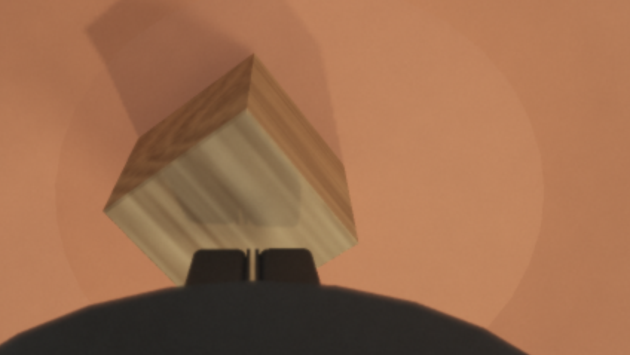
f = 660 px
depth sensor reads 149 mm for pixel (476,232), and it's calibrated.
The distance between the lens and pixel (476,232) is 149 mm.
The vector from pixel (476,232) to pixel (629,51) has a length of 48 mm.
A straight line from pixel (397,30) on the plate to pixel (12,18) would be 72 mm long.
